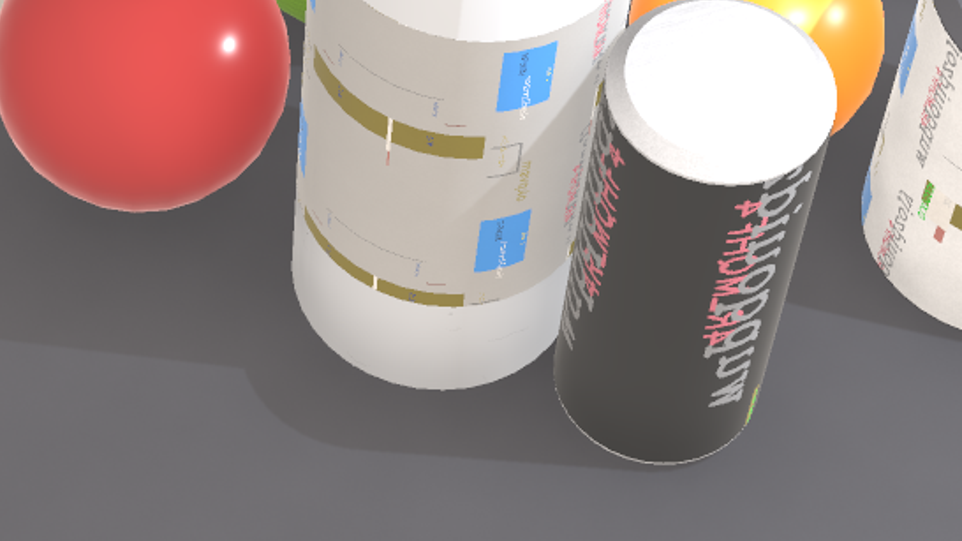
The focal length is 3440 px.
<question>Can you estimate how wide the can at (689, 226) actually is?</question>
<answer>5.2 cm</answer>
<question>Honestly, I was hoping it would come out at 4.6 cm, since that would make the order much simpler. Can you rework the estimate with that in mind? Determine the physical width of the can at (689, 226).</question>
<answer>5.2 cm</answer>
